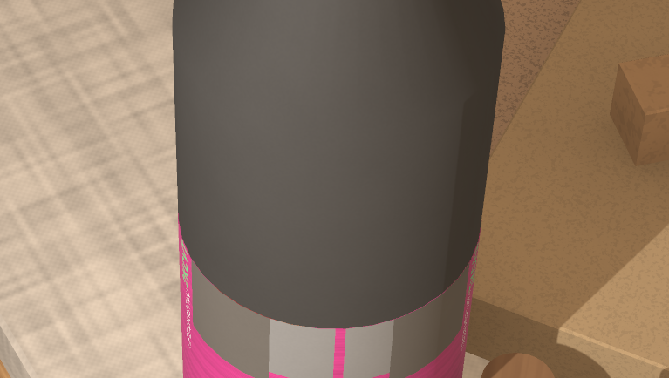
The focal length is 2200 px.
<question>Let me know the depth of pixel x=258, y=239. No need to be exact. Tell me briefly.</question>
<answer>Close to 59 cm.</answer>
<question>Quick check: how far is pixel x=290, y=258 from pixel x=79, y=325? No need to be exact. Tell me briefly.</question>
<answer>Looks like 23 cm.</answer>
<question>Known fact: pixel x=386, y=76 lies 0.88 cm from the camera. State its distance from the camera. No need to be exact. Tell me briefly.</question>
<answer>0.88 cm can't be right. It looks like about 55 cm.</answer>
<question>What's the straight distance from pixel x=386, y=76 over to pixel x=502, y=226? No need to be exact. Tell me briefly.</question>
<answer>I'd say 20 cm.</answer>
